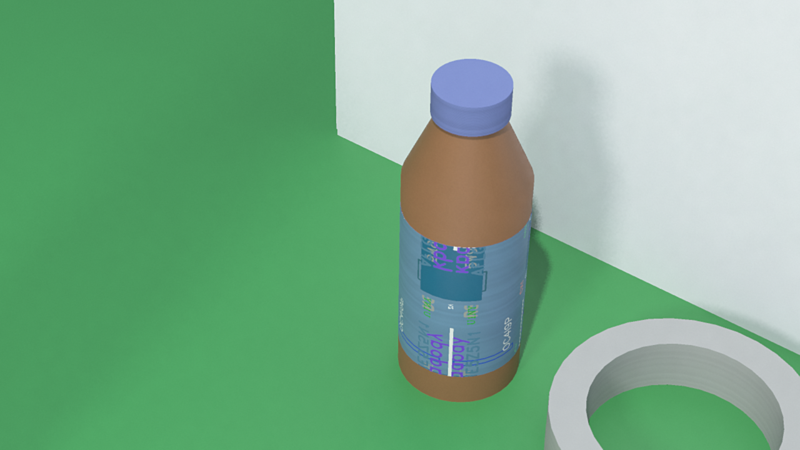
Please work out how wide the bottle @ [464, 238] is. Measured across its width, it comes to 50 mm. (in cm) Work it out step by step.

True size = 5.0 cm (your figure)
Answer: 5.0 cm
